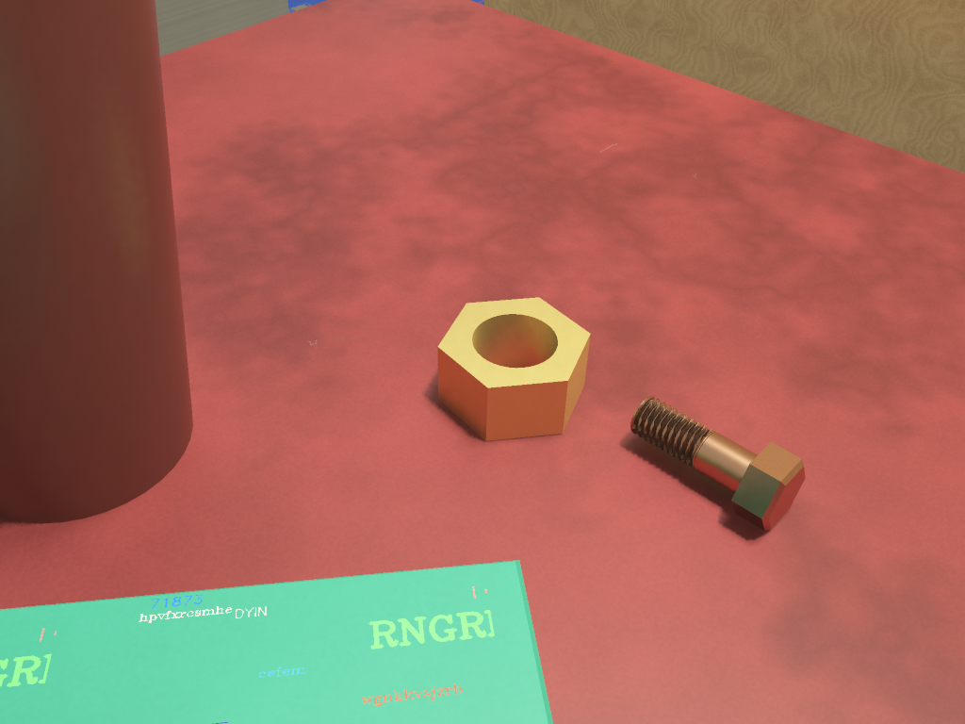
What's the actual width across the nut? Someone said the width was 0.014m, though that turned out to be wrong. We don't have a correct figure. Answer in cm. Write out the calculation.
Distance ~ 23.4 cm
Endpoints: (438, 374), (587, 363)
Size in the image = sqrt((587 - 438)**2 + (374 - 363)**2) = 149 px
Focal length ~ 980 px
Actual size = distance * size in the image / focal length = 23.4 * 149 / 980 = 3.6 cm
